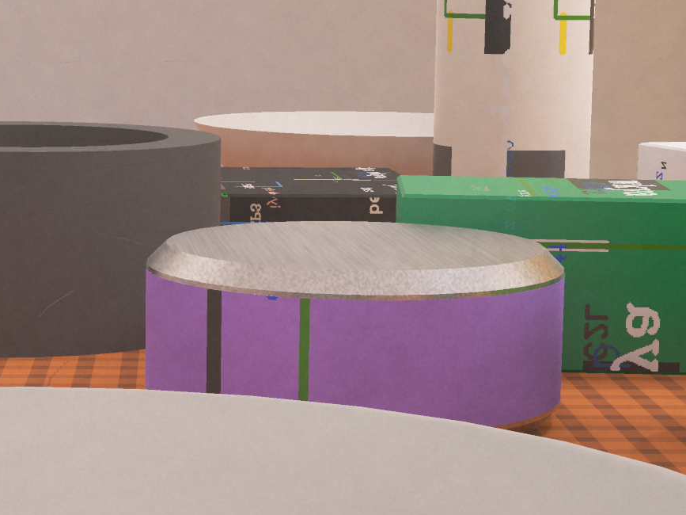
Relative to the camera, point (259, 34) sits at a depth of 338 cm.
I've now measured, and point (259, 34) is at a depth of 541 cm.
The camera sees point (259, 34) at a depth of 541 cm.
